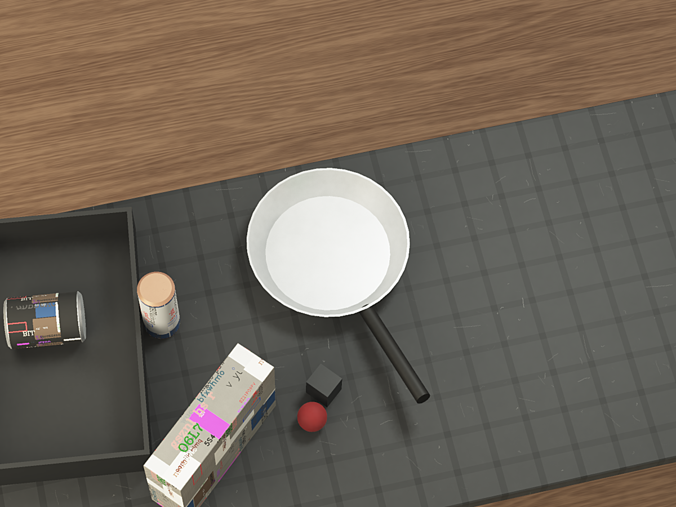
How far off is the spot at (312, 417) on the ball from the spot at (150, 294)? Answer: about 0.29 meters
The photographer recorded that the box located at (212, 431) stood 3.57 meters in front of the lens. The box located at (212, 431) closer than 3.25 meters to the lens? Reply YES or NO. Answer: NO
